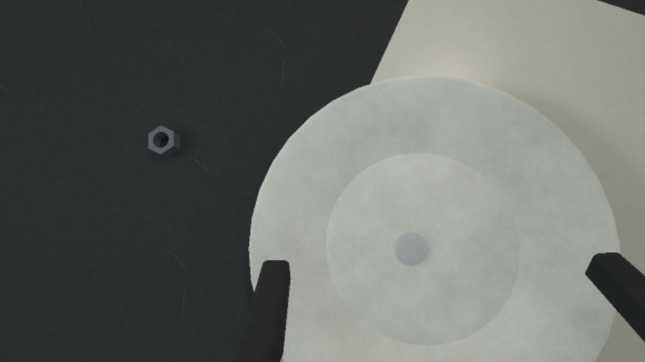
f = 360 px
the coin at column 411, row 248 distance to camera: 9.4 in
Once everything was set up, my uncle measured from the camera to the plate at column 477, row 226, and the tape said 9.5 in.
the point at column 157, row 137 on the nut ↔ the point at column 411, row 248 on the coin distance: 8 in
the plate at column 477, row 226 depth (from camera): 9.5 in
